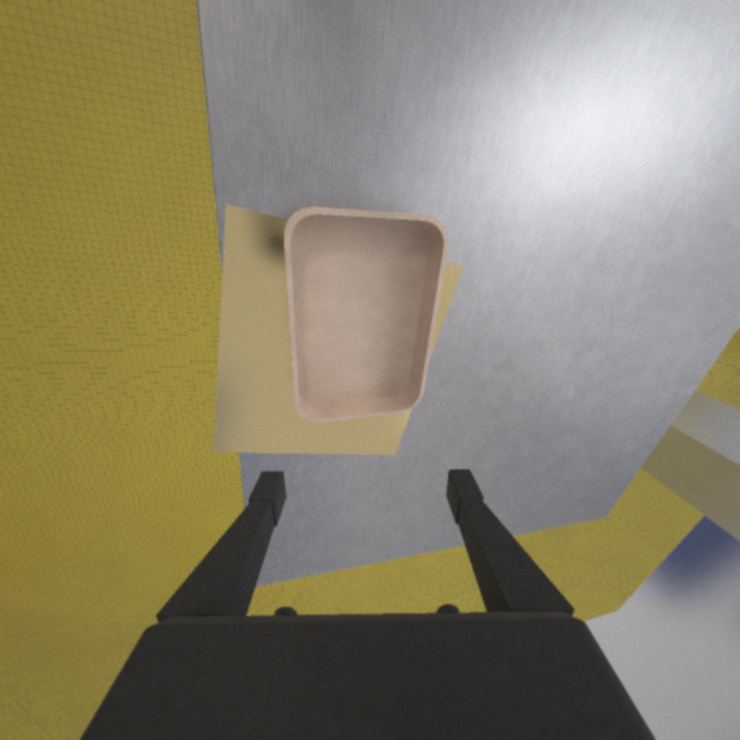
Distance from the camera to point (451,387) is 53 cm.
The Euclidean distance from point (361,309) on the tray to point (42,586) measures 243 cm.
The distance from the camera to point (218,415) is 44 cm.
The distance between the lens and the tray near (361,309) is 42 cm.
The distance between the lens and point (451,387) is 53 cm.
